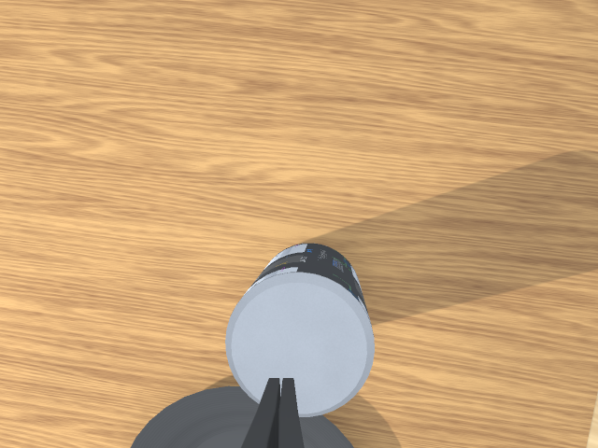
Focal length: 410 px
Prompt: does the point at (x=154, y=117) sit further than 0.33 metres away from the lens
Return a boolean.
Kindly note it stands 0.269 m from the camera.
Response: false

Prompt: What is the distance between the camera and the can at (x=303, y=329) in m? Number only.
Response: 0.175

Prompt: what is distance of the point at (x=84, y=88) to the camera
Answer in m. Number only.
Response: 0.271

